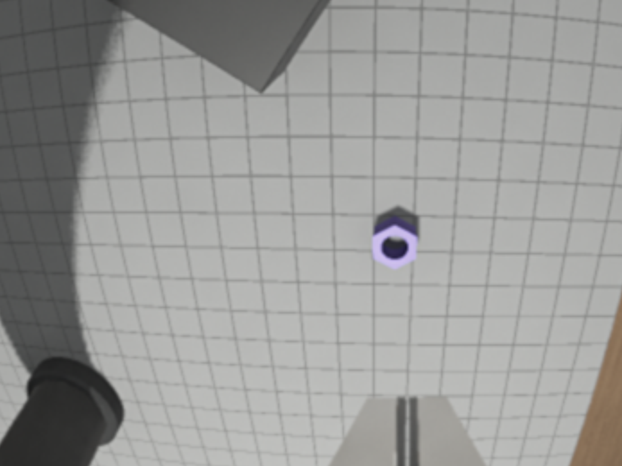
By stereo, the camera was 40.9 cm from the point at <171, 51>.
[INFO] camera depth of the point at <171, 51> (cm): 40.9
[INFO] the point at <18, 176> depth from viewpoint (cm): 47.9
